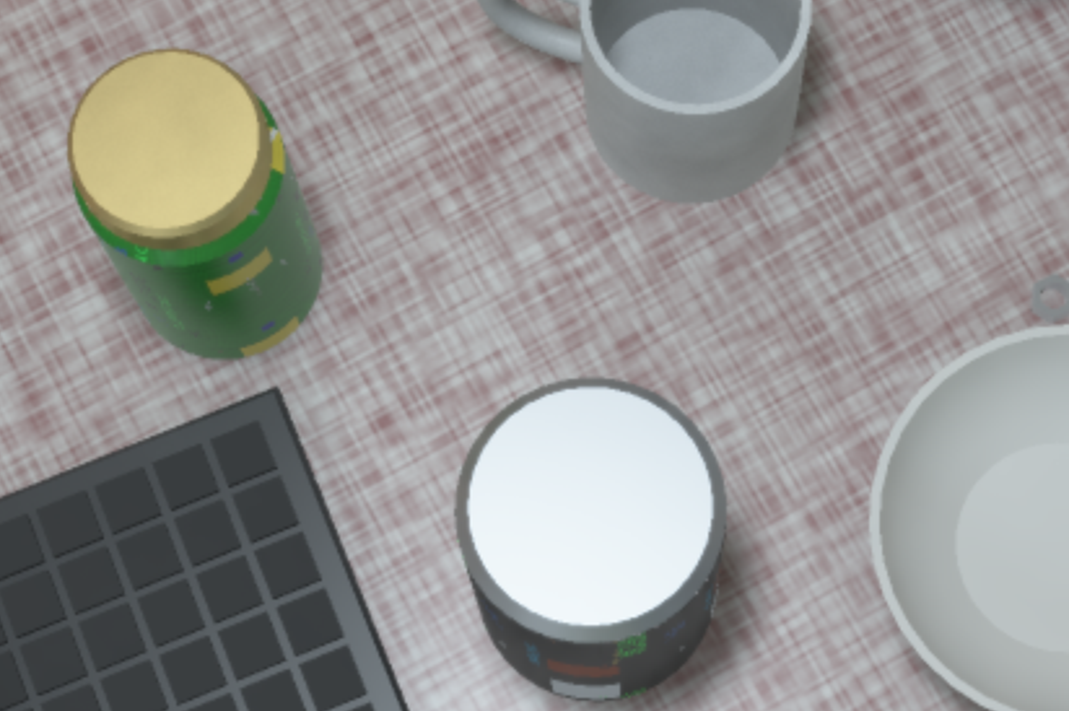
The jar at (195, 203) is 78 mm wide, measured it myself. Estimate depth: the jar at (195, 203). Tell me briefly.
1003 mm from the camera.
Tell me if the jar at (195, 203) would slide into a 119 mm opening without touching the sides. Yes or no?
Yes.
